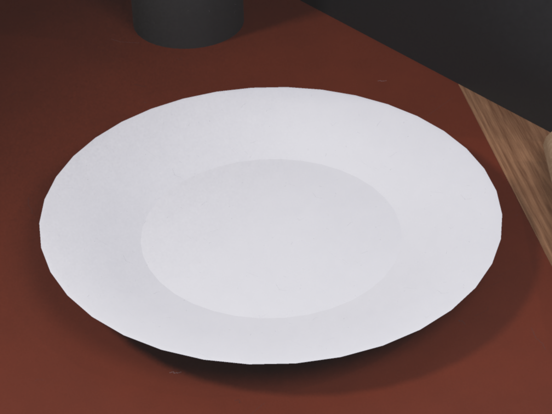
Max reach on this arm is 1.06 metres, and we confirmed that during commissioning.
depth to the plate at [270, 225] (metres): 0.73
